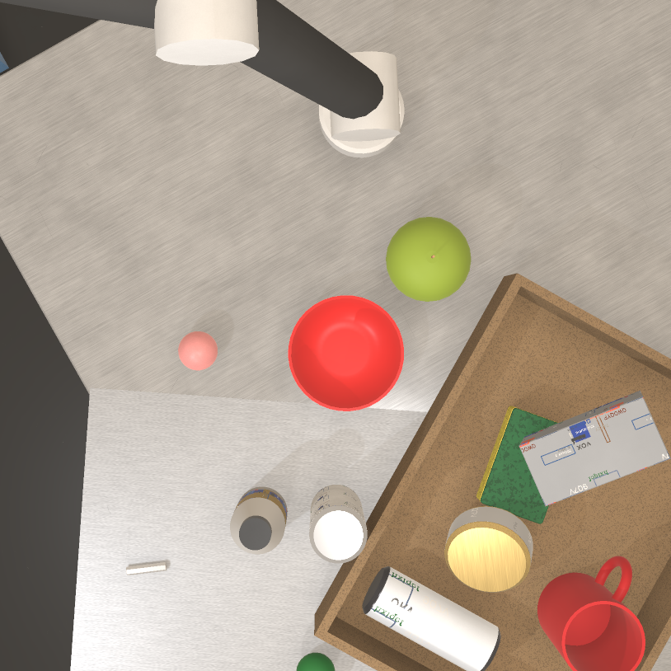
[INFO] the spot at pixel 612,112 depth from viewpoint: 109.5 cm
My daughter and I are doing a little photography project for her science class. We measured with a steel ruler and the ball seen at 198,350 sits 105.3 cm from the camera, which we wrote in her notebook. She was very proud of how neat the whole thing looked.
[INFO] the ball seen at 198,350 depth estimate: 105.3 cm
